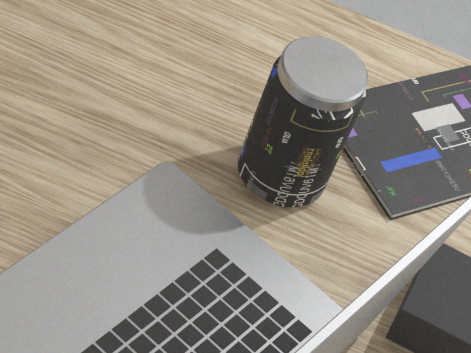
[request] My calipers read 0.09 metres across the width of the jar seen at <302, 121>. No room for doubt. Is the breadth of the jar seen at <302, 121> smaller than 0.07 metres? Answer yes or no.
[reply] No
